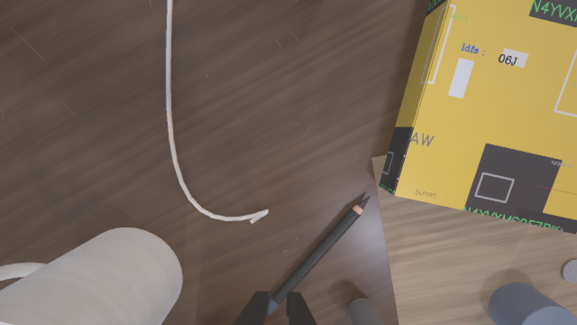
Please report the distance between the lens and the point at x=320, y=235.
Roughly 203 millimetres.
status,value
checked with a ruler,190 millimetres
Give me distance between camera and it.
That's 190 millimetres.
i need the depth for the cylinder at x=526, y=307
174 millimetres from the camera.
